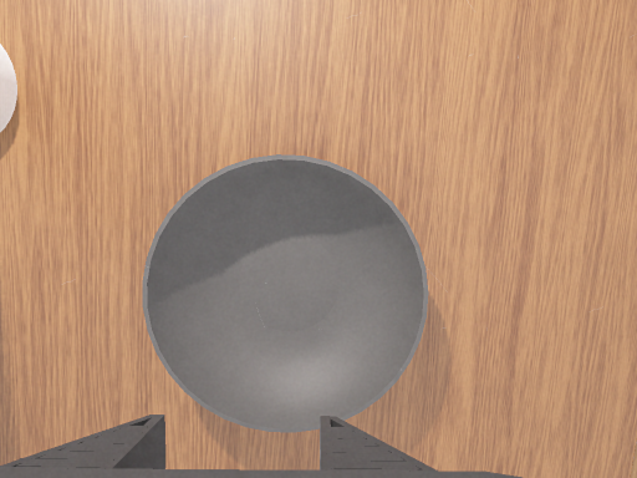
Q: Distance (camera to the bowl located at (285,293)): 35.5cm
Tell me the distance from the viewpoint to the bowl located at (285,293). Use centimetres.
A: The stated value is 35.5cm.
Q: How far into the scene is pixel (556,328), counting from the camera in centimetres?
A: 36.7cm from the camera.
